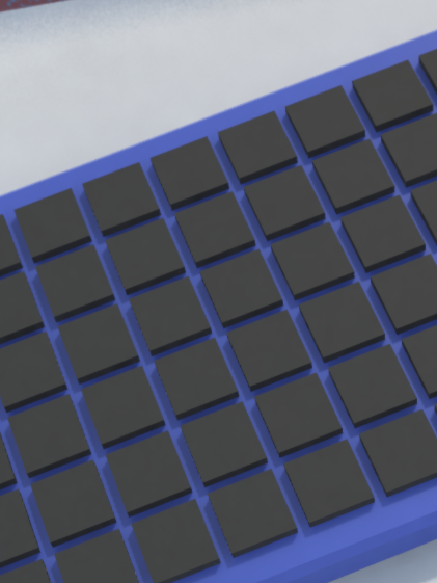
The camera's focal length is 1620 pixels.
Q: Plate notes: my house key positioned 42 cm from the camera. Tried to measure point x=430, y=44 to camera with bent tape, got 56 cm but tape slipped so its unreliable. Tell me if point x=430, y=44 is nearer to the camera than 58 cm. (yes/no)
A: Yes
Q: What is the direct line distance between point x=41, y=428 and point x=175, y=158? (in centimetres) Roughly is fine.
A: 8 cm
